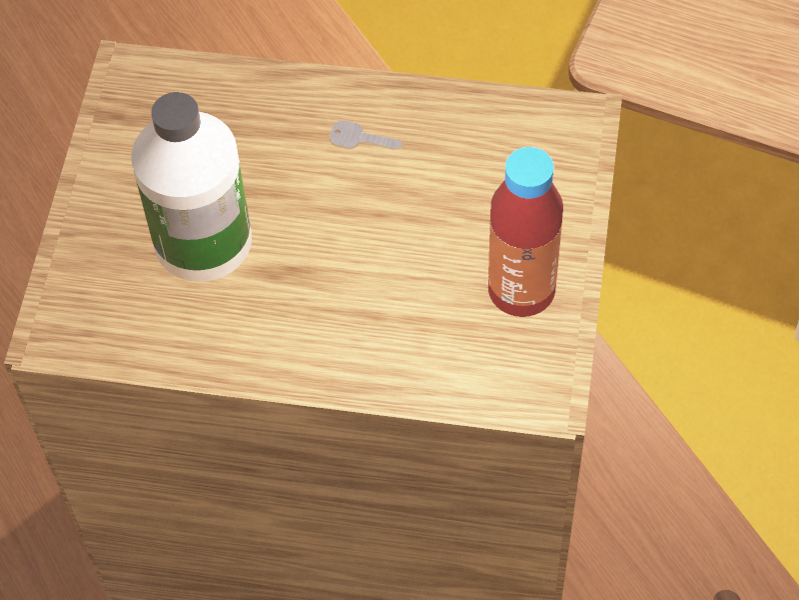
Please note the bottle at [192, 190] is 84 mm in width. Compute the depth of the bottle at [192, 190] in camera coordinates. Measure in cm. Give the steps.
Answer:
True size: about 8.4 cm (given)
Endpoints: (140, 196), (241, 177)
Size in the image = sqrt((241 - 140)^2 + (196 - 177)^2) = 103 px
Focal length: about 1800 px
Distance = focal length * true size / size in the image = 1800 * 8.4 / 103 = 146.8 cm
